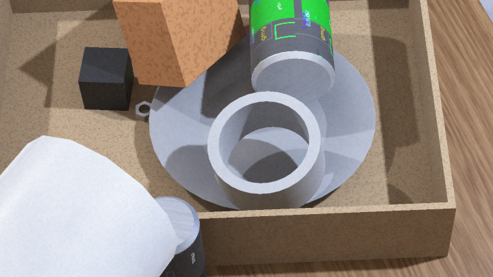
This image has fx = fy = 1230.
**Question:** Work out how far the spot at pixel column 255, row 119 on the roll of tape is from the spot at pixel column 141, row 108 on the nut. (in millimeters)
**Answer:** 127

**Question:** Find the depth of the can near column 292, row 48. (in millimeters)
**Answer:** 1057

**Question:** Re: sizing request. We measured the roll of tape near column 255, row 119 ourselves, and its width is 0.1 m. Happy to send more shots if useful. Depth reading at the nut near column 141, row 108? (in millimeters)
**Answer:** 1189

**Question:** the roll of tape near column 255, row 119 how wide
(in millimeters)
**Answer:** 100

